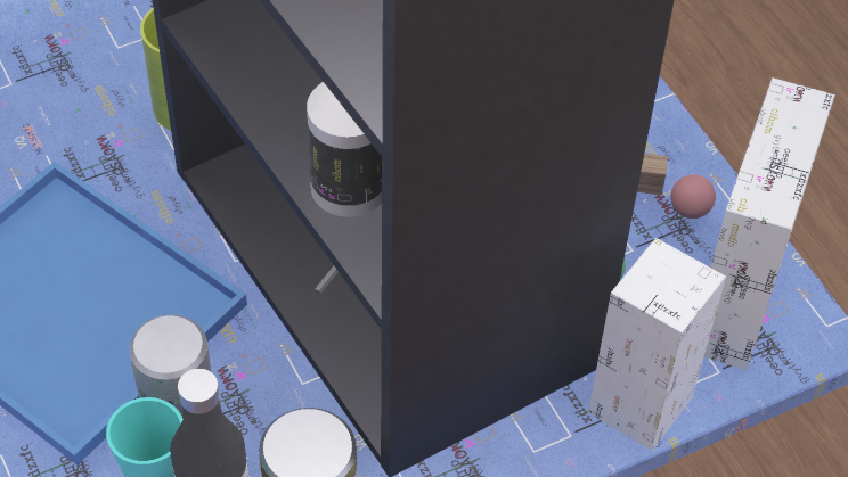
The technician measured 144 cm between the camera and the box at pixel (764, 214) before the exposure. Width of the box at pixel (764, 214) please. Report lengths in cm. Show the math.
Depth ≈ 144.0 cm (as stated)
Endpoints: (725, 212), (790, 232)
Span in pixels = √((790 - 725)² + (232 - 212)²) = 68 px
Focal length ≈ 1760 px
Actual span = depth · span in pixels / focal length = 144.0 · 68 / 1760 = 5.6 cm
